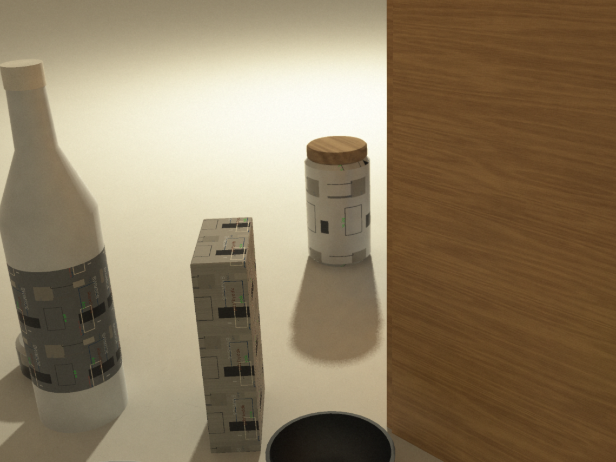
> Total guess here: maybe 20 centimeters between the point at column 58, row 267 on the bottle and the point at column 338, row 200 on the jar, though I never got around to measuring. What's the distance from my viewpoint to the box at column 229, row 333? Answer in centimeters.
Roughly 57.6 cm from the viewpoint.
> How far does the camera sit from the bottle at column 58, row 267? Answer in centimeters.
About 59.3 cm from the camera.
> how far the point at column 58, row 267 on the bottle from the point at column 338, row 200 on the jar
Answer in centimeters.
They're about 37.2 cm apart.
